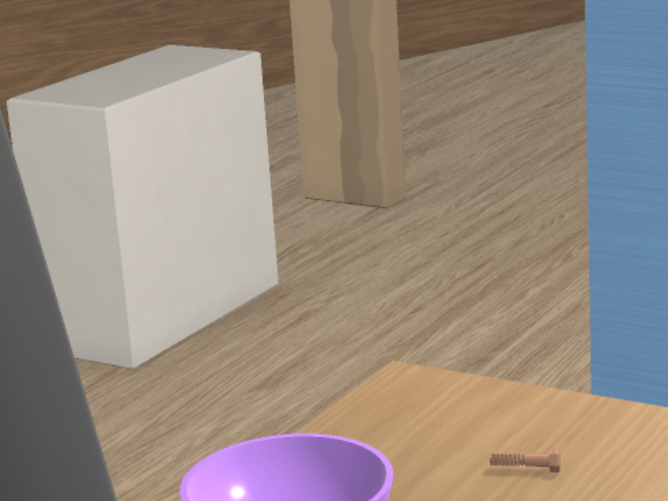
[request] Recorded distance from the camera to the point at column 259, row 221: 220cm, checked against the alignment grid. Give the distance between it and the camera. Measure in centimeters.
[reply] 220cm
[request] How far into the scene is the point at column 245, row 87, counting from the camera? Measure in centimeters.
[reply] about 213.8cm
